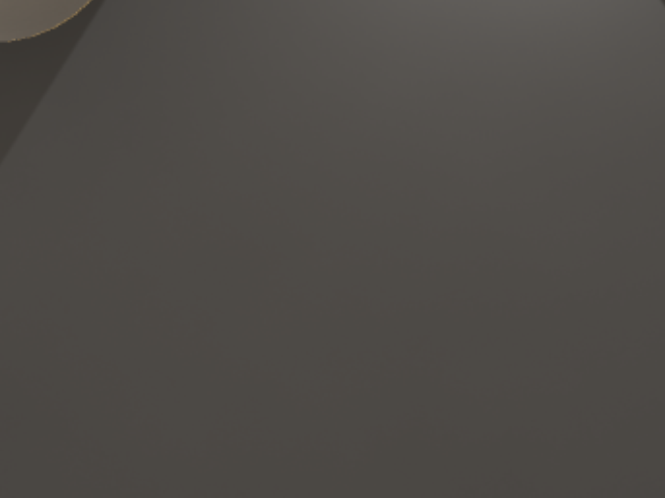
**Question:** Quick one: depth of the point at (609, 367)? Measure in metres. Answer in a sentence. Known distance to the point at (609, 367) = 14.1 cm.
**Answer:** It's 0.141 meters away.

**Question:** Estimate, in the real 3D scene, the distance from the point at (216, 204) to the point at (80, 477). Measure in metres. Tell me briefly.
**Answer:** 0.063 meters

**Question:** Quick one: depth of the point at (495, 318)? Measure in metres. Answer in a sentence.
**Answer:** That's 0.138 meters.

